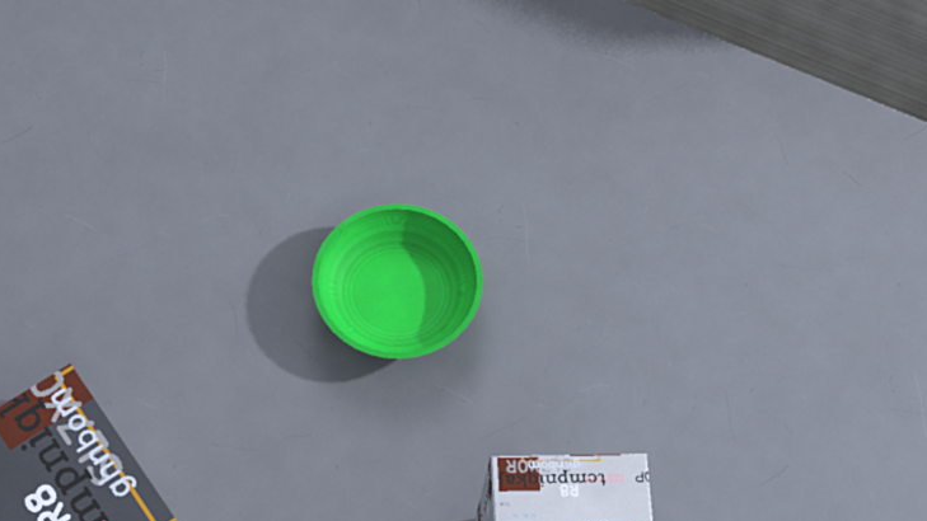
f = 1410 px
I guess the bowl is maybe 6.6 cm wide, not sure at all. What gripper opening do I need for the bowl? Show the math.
Depth ≈ 70.7 cm
Edge pixels: (340, 224), (454, 338)
Size in the image = √((454 - 340)² + (338 - 224)²) = 161 px
True size = depth · size in the image / focal length = 70.7 · 161 / 1410 = 8.1 cm
